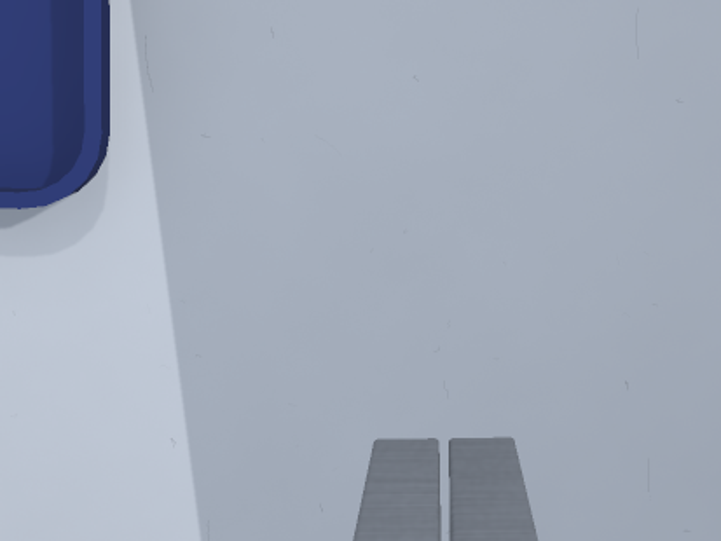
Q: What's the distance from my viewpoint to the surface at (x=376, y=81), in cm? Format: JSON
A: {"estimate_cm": 31.9}
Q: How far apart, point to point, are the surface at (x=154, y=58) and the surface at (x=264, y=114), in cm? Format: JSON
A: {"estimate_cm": 3.7}
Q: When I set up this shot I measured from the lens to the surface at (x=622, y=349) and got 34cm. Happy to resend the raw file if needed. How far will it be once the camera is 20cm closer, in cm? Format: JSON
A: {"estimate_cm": 14}
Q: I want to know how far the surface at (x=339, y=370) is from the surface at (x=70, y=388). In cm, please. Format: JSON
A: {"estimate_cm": 8.6}
